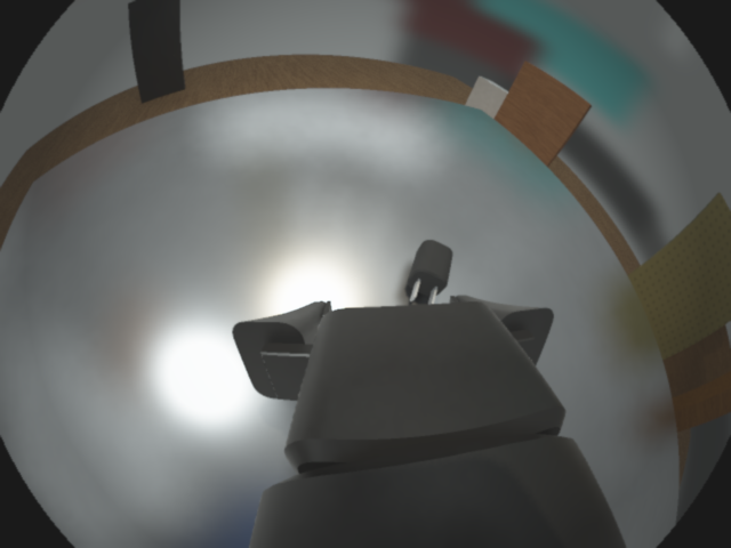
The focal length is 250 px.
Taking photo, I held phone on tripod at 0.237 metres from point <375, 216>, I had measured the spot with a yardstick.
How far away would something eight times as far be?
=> 1.896 metres
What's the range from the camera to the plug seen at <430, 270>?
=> ~0.178 metres
